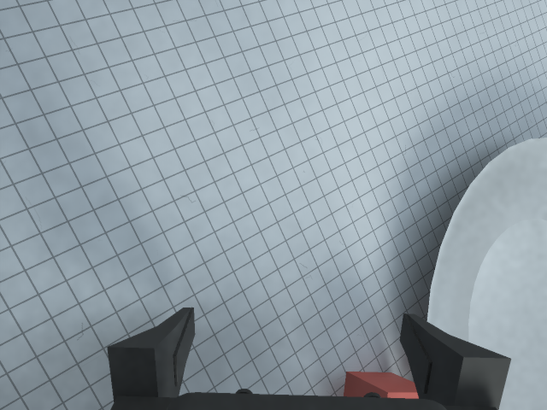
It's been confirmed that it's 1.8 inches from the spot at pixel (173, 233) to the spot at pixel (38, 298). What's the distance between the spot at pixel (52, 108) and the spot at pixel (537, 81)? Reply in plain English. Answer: It comes to 10.5 inches.
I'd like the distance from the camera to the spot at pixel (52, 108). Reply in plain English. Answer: 5.1 inches.
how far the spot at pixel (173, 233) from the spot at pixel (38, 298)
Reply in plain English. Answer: I get 1.8 inches.
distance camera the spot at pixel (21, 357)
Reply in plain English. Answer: The camera is 4.8 inches from the spot at pixel (21, 357).
